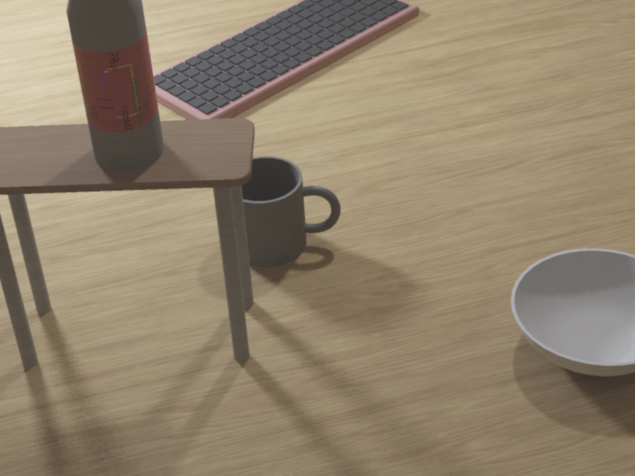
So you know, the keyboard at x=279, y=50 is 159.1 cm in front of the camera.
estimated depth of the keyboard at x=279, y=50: 159.1 cm
